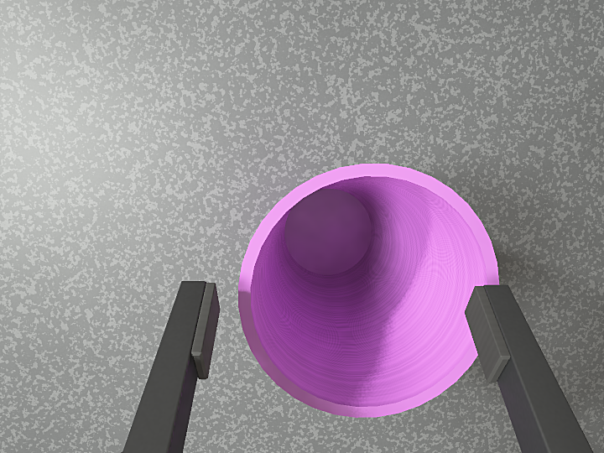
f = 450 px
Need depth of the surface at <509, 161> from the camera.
8.2 inches, roughly.
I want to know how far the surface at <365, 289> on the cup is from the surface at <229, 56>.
Approximately 4.5 inches.
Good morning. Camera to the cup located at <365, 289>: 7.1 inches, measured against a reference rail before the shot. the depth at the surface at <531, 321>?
That's 8.6 inches.
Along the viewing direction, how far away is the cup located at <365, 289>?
The stated value is 7.1 inches.
